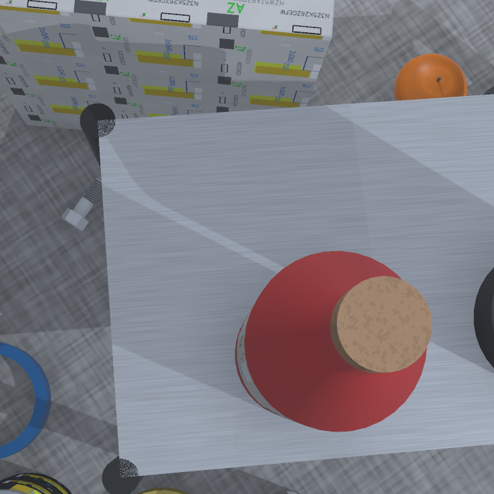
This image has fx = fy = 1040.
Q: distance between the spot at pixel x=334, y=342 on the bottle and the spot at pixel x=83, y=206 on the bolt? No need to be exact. 56 cm
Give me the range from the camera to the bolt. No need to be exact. 87 cm
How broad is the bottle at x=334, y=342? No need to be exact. 7 cm
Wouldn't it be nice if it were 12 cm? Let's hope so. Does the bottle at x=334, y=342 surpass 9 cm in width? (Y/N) N
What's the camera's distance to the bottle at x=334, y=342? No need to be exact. 34 cm
